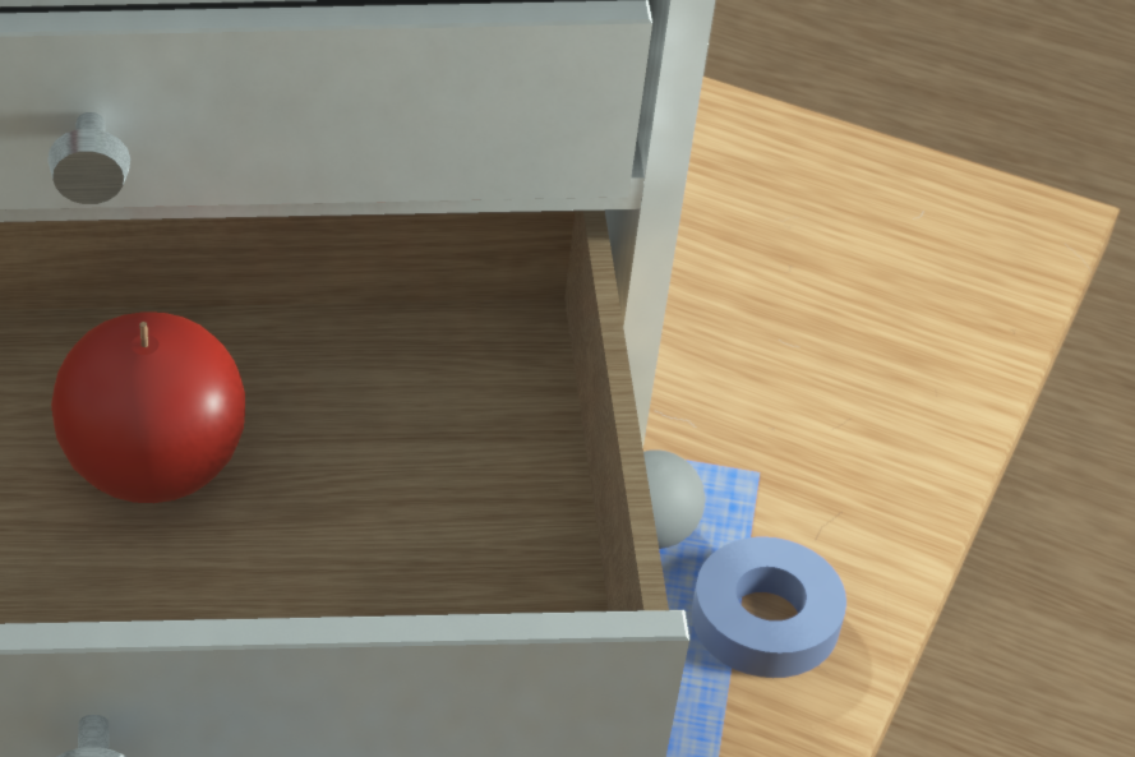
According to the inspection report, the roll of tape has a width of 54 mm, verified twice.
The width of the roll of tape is 54 mm.
